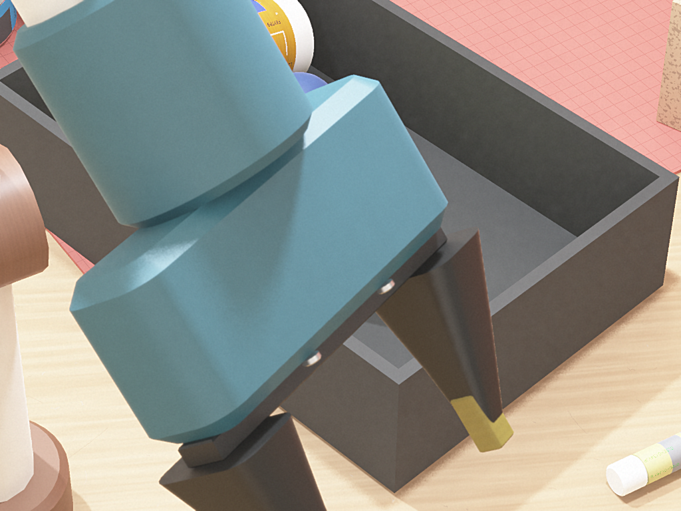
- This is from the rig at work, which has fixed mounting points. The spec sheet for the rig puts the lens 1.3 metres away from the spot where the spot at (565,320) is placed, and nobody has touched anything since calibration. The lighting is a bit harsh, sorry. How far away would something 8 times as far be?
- 10.4 metres.
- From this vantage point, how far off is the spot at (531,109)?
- Approx. 1.369 metres.
